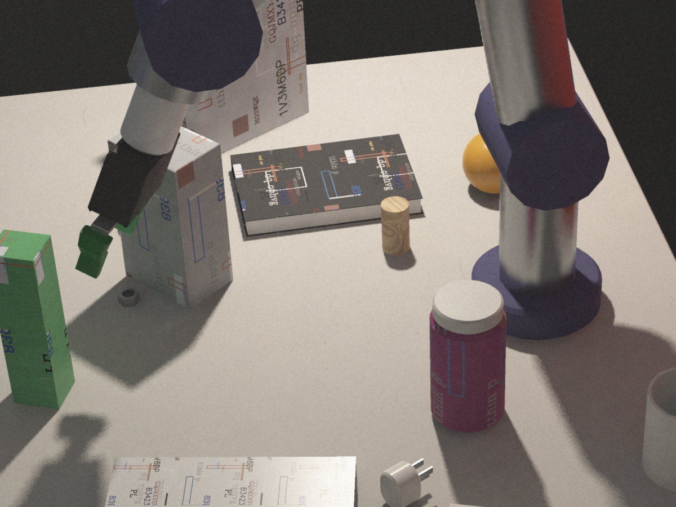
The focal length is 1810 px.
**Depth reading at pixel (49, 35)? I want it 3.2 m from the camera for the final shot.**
About 4.13 m.

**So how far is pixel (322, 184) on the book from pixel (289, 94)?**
0.17 m or so.

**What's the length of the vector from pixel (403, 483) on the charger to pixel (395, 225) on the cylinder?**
0.37 m

